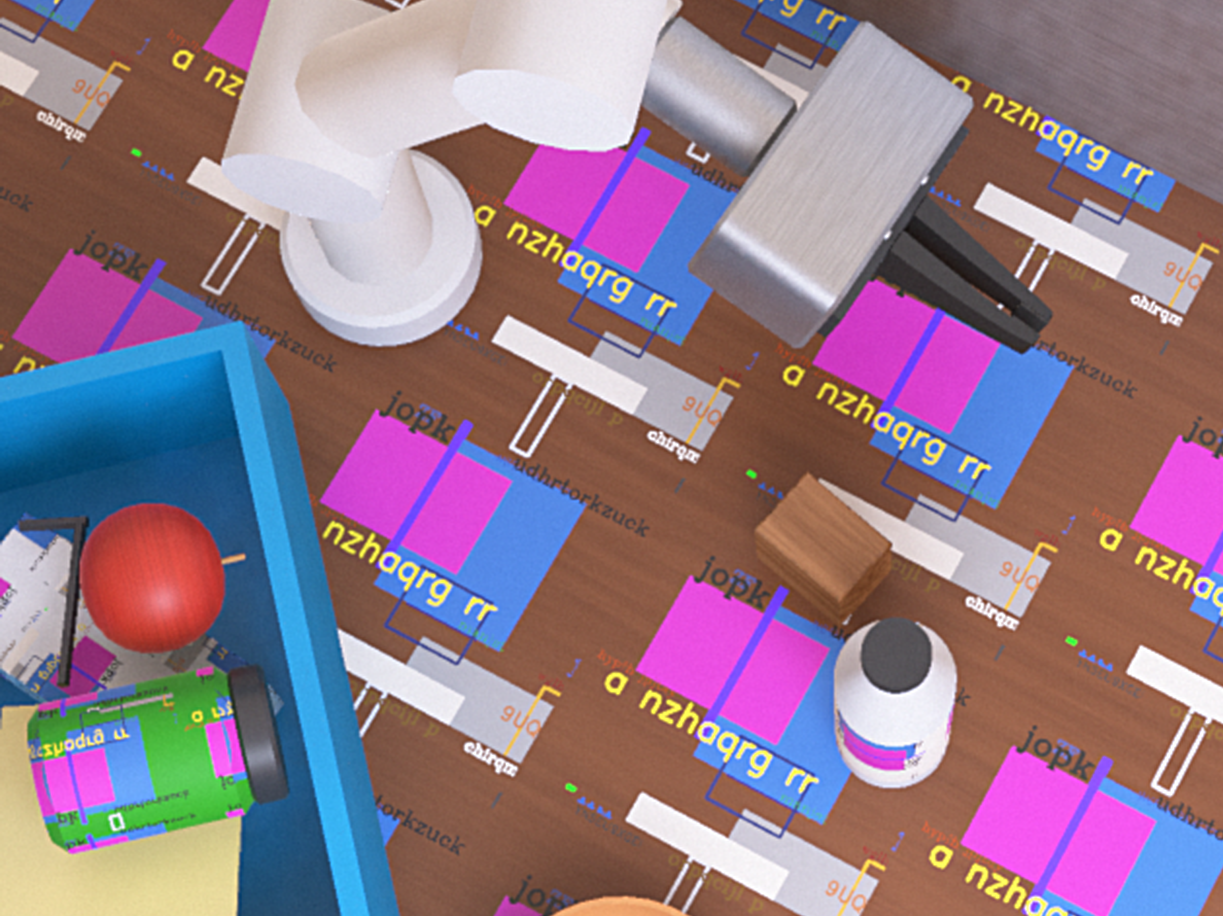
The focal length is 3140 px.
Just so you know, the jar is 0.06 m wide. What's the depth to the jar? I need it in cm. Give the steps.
Actual size = 6.0 cm, as given
Edges: (140, 684), (172, 830)
Size in the image = sqrt((172 - 140)**2 + (830 - 684)**2) = 149 px
Depth = focal length * actual size / size in the image = 3140 * 6.0 / 149 = 126.4 cm
